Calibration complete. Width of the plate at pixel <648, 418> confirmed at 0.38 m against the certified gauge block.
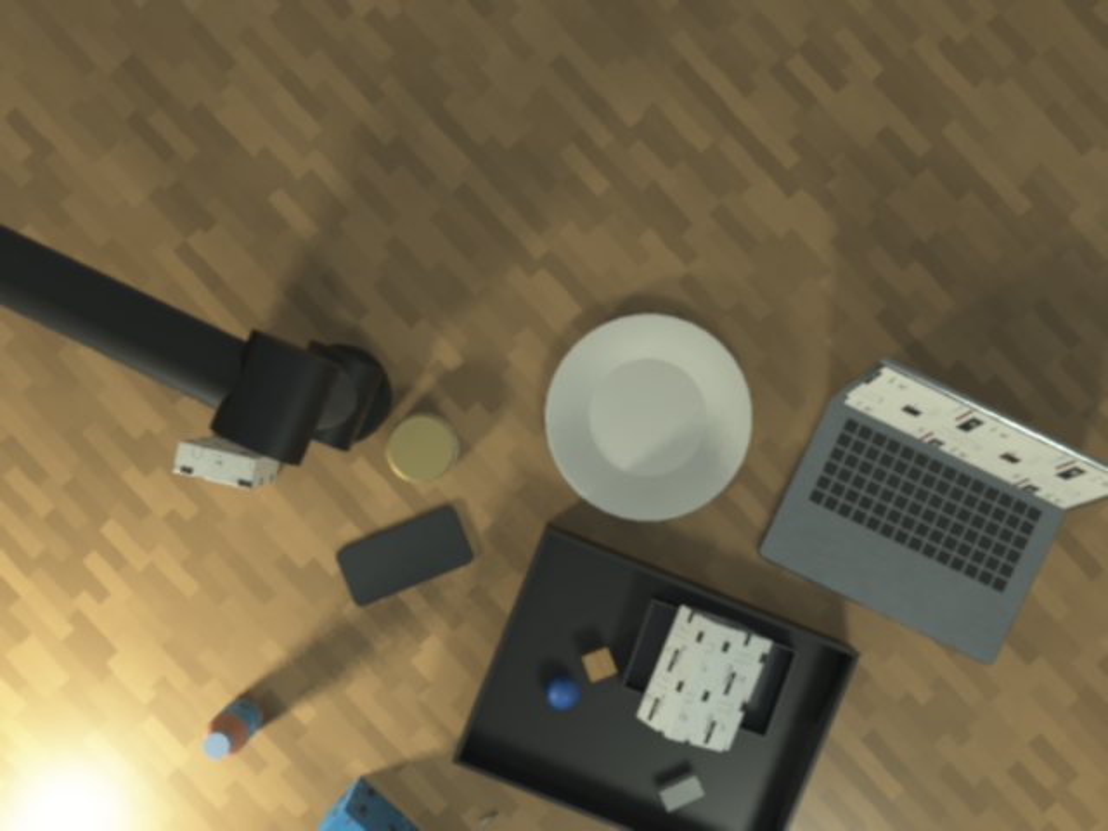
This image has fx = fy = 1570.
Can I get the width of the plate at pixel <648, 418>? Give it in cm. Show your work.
Real span ≈ 38.0 cm, as given
Answer: 38.0 cm
